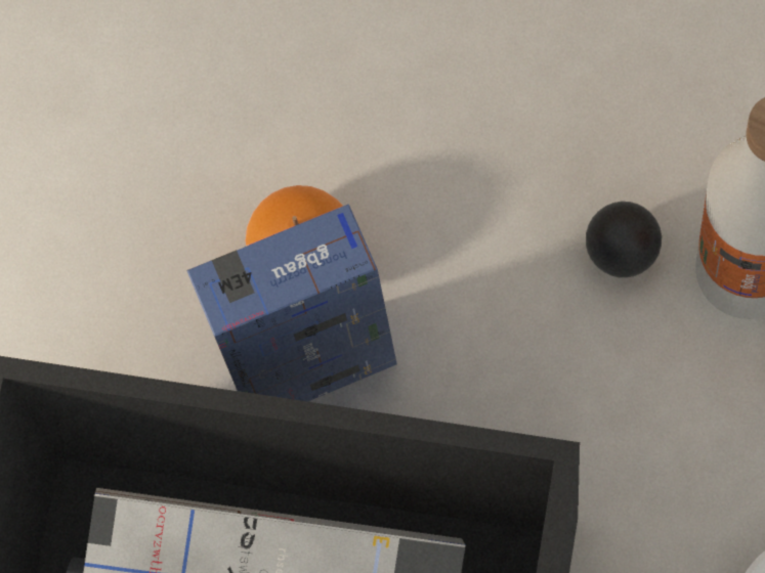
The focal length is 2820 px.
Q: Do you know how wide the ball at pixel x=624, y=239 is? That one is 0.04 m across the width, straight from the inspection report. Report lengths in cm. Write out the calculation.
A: Actual span = 4.0 cm (as stated)
Answer: 4.0 cm
